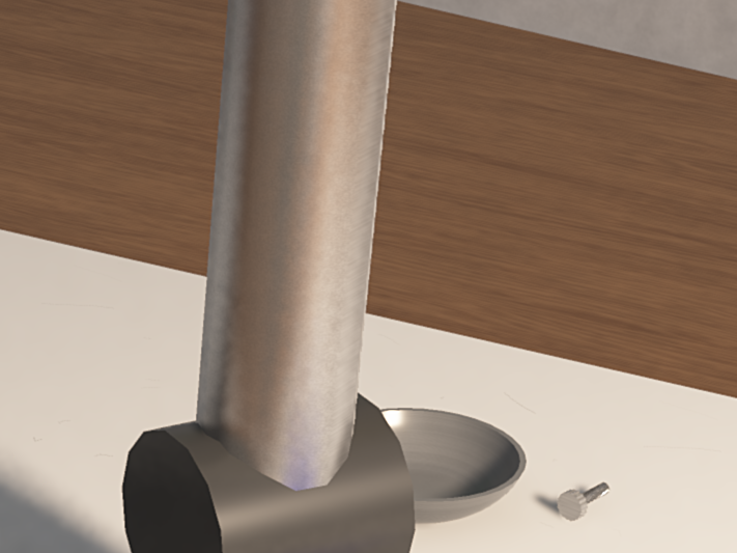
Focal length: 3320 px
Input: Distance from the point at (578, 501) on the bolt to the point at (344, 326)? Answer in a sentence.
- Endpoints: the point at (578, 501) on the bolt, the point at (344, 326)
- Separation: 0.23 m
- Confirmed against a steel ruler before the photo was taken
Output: A string stretched from the point at (578, 501) on the bolt to the point at (344, 326) would measure 0.23 m.
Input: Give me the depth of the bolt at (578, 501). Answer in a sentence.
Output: In camera coordinates, the bolt at (578, 501) has a depth of 1.14 m.
